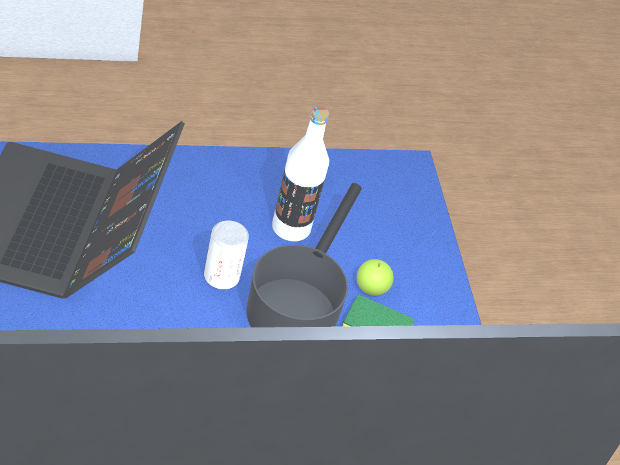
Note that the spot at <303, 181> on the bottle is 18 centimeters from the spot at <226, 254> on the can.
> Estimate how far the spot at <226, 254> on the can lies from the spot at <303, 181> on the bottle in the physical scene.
18 centimeters
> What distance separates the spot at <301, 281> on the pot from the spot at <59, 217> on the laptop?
42 centimeters
